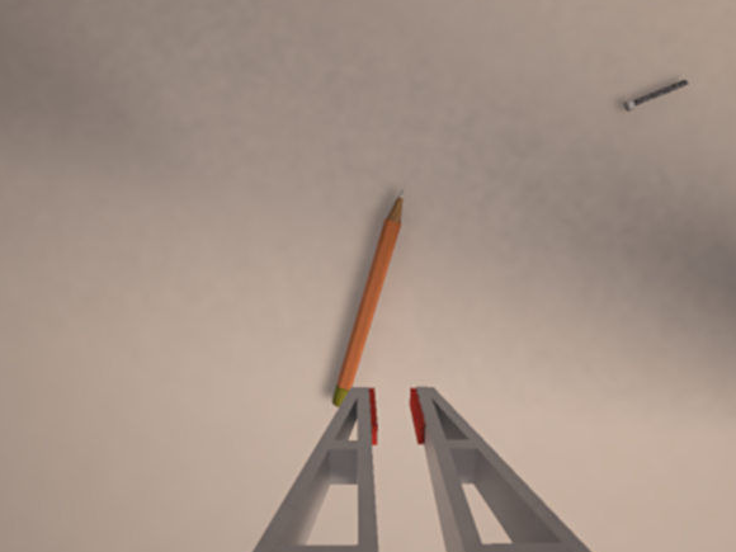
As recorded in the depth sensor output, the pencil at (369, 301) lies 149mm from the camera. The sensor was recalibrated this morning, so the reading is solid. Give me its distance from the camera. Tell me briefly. The range from the camera to the pencil at (369, 301) is 149mm.
